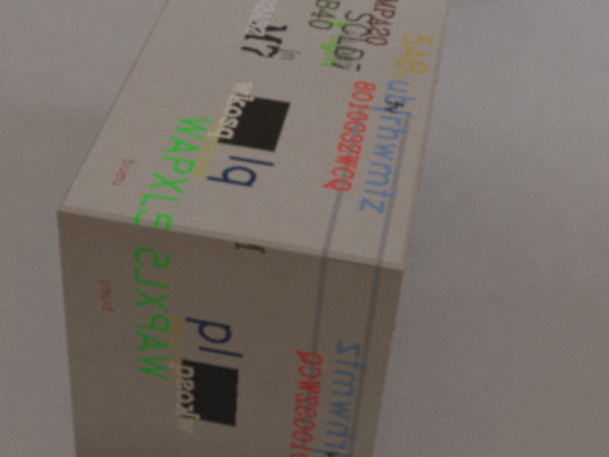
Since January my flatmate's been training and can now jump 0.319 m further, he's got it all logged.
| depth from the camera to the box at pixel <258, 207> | 0.218 m |
